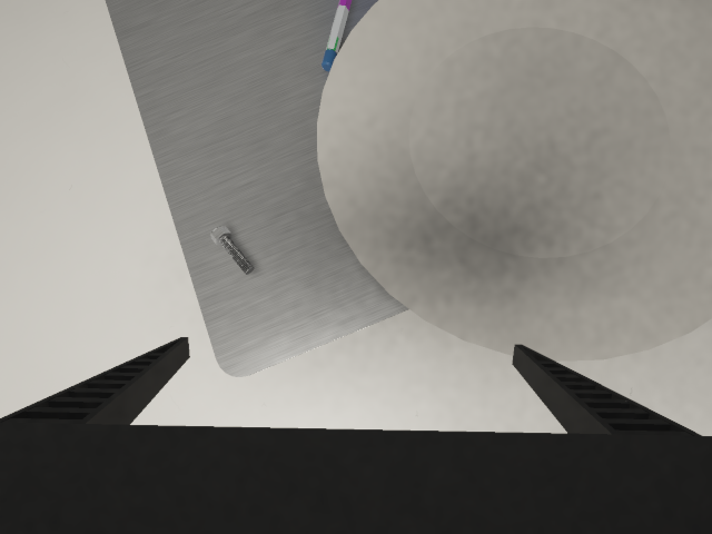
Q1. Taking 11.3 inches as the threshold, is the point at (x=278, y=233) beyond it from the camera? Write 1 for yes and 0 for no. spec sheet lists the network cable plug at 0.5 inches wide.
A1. 0

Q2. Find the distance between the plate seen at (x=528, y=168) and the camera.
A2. 7.9 inches

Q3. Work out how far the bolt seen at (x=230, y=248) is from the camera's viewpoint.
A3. 8 inches

